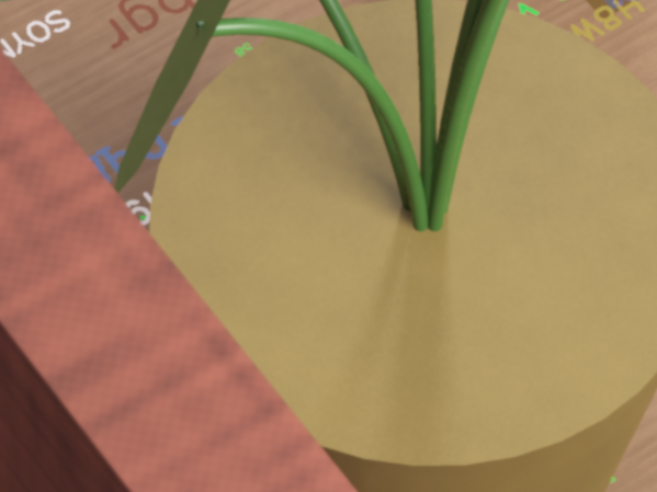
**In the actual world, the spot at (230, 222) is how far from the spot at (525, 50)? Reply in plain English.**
The distance is about 0.09 metres.

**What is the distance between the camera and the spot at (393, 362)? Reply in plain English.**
Depth: 0.978 metres.

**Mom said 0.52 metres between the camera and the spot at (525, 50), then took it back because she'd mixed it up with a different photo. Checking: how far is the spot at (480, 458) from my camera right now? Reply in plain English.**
0.963 metres, roughly.

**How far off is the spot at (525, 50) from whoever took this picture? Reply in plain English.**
It's 1.028 metres away.

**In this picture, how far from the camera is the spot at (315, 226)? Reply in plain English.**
About 0.999 metres from the camera.

